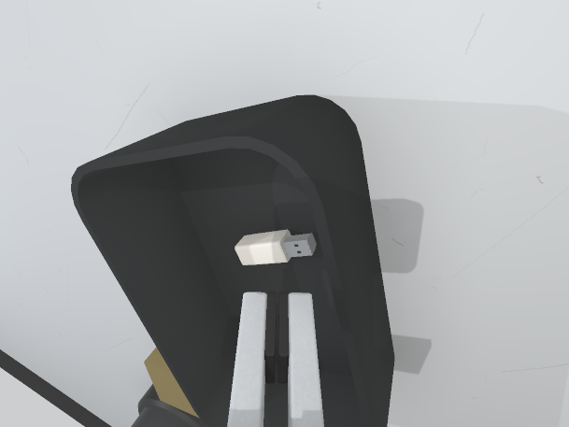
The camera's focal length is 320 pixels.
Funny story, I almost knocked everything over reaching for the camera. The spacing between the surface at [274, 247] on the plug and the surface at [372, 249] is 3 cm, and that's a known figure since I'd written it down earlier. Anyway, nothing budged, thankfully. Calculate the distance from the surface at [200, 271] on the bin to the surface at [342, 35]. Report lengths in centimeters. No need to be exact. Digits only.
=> 9
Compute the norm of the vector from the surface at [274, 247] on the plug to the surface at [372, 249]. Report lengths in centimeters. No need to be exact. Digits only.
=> 3
